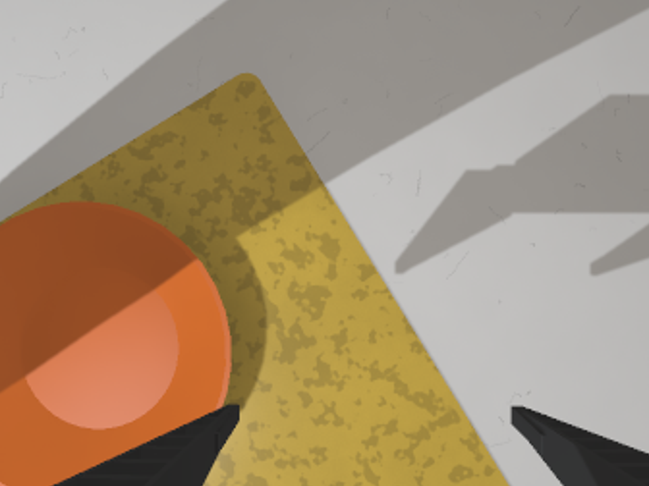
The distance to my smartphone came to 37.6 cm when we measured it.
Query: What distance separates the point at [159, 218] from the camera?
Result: 25.5 cm from the camera.
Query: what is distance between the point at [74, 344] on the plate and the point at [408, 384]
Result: About 19.2 cm, straight-line.
